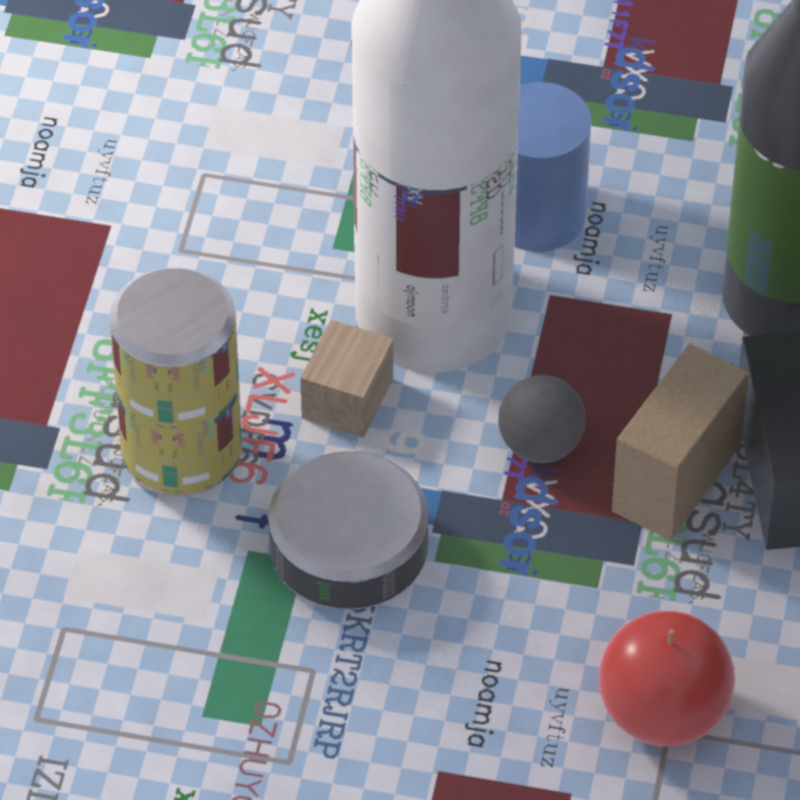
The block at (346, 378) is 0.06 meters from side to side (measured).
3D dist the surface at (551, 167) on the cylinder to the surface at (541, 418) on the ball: 0.2 meters
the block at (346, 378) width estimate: 0.06 meters
